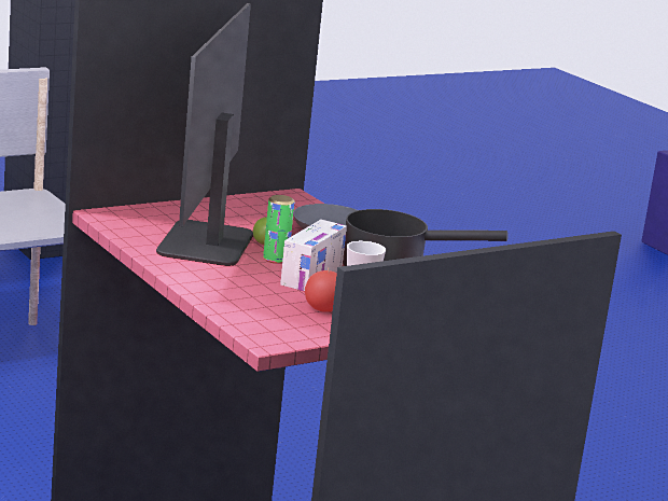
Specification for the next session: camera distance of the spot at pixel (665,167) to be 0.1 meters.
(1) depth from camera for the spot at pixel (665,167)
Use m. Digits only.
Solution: 6.45
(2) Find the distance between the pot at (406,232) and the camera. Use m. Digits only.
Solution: 3.39
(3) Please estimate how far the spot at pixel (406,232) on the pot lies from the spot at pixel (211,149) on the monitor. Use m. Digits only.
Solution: 0.46
